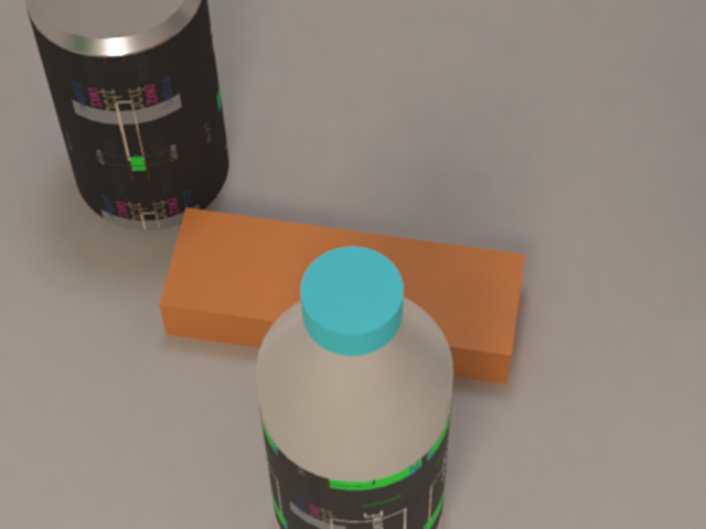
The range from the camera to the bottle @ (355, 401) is 18.9 inches.
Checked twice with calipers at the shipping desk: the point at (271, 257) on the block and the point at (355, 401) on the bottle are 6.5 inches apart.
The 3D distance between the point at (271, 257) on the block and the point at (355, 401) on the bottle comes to 6.5 inches.
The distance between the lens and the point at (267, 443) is 20.7 inches.
